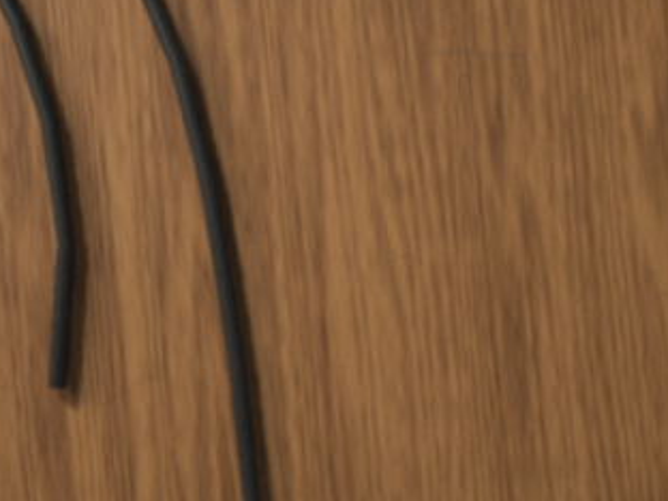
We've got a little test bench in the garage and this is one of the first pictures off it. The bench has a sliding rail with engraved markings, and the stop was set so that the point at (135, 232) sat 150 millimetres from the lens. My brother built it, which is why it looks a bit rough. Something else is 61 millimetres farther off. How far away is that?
211 millimetres

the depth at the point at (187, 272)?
about 150 millimetres

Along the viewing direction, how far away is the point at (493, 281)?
about 149 millimetres

